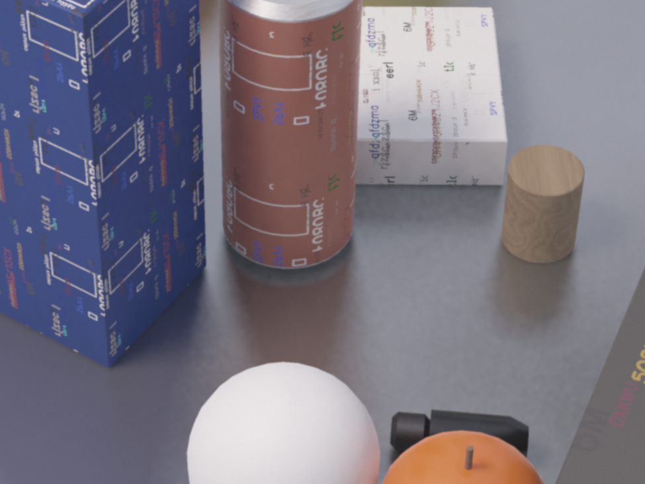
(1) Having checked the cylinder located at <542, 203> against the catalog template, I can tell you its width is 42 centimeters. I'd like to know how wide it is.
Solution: About 2.9 centimeters, going by the photo. Is 42 centimeters a typo?
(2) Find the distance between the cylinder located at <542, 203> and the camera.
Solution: 84 centimeters
